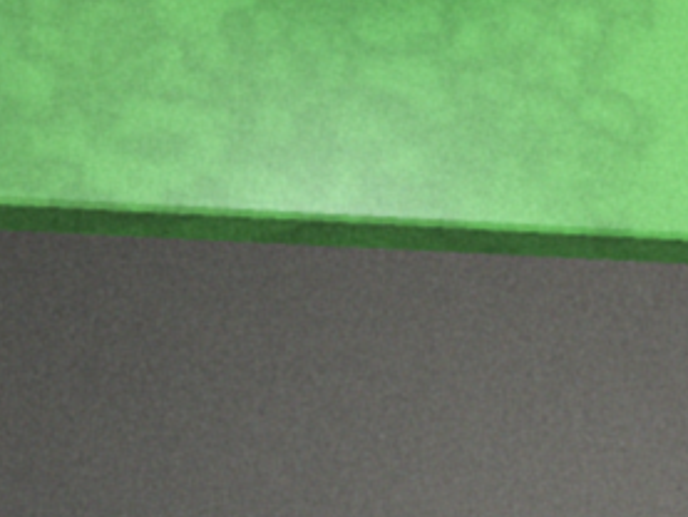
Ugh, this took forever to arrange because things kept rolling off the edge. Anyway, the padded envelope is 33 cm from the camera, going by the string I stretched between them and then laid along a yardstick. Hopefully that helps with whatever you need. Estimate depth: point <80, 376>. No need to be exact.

Roughly 119 cm

